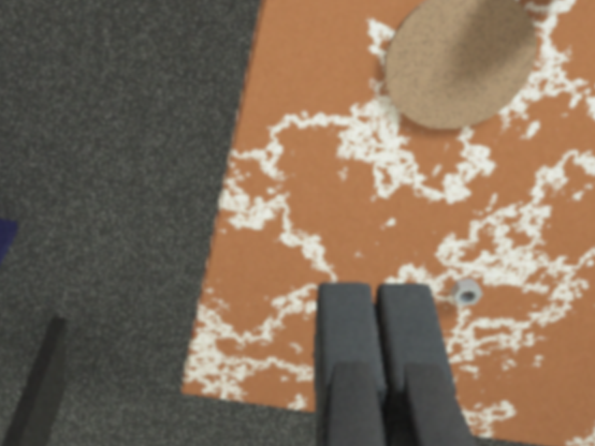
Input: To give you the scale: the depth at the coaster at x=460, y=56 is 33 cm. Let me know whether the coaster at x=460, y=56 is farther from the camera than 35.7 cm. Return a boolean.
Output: False
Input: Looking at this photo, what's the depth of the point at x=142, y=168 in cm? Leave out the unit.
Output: 137.1
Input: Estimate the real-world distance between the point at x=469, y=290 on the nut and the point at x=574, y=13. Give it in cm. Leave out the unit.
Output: 18.9
